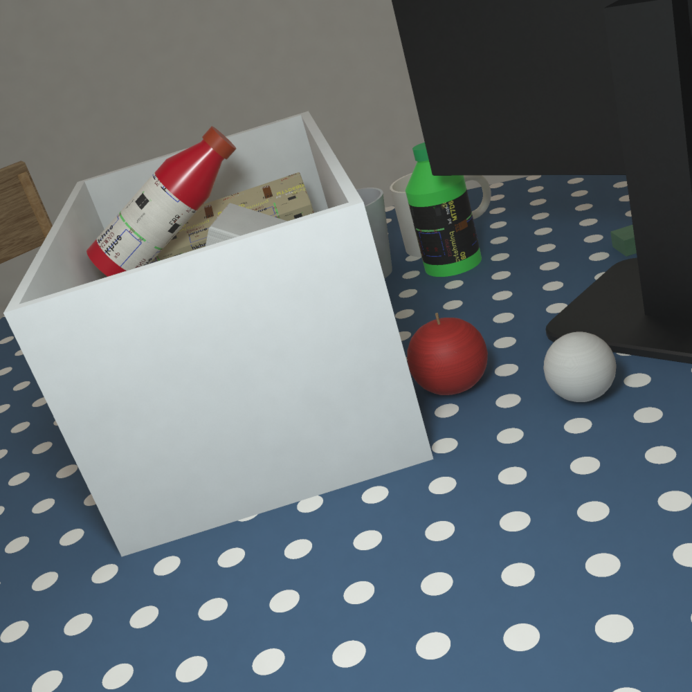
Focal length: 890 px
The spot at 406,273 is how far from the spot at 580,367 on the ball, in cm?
40.5
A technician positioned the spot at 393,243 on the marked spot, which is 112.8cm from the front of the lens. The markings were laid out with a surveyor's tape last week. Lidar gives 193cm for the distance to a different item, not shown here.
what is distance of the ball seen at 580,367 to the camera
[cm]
66.6
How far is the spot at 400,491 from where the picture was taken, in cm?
65.9
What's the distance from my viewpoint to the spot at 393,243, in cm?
112.8
